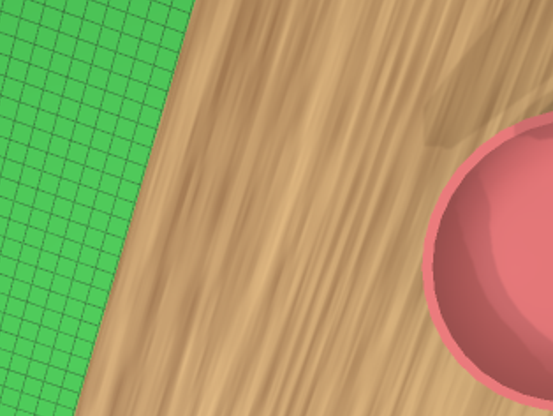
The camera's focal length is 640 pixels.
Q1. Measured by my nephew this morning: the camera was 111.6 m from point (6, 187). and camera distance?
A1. Roughly 111.6 cm. The 111.6 m figure must have the wrong number or unit.

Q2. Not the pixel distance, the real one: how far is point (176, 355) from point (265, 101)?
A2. About 8.6 cm.

